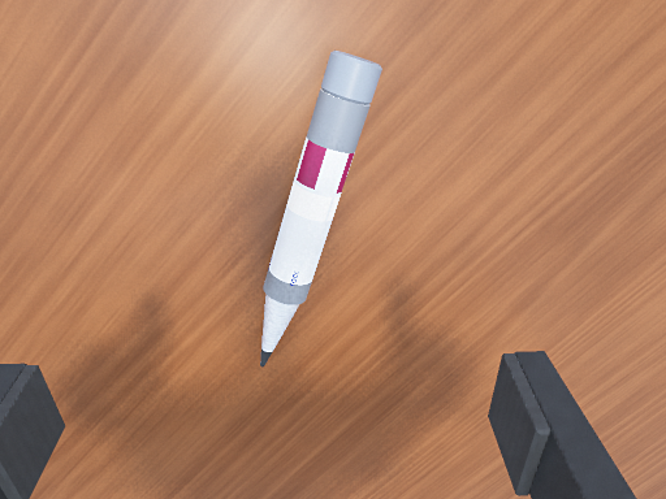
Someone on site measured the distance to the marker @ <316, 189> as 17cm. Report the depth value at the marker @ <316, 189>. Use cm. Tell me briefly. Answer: The marker @ <316, 189> has a depth from the camera of 17 cm.
